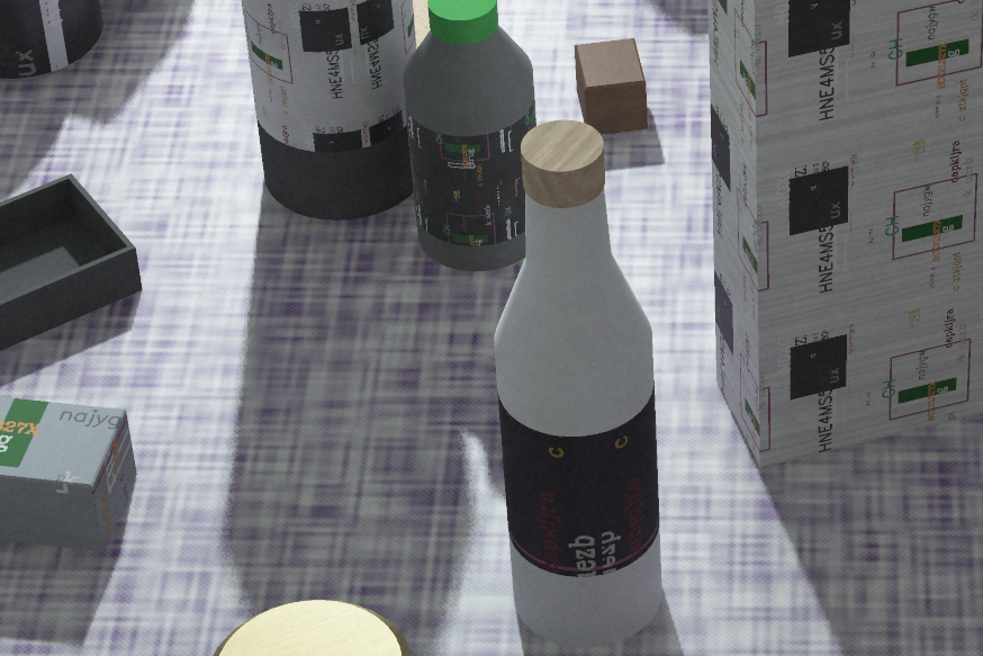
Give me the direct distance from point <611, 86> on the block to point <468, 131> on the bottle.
Around 13 centimeters.
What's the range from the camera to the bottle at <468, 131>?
Around 148 centimeters.
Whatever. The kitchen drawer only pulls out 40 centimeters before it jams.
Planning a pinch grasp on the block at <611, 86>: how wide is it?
Around 3 centimeters.
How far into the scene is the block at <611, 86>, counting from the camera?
Around 158 centimeters.
